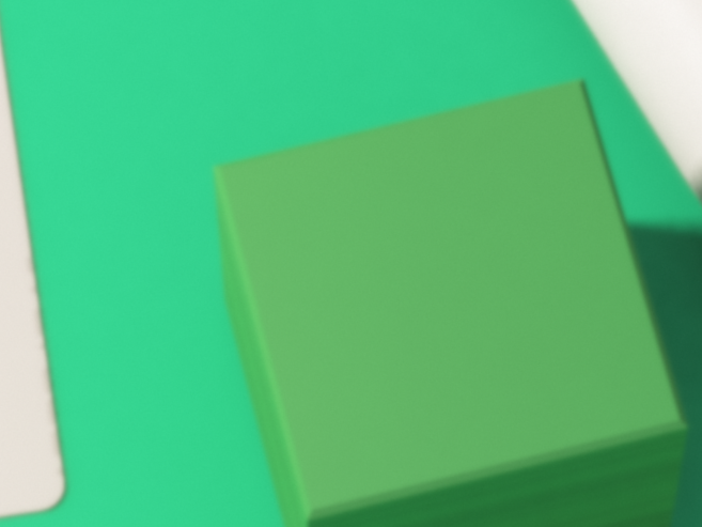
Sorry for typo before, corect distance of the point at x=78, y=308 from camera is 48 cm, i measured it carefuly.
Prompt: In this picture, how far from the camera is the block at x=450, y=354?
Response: roughly 44 cm

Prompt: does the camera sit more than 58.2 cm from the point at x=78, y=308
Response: no

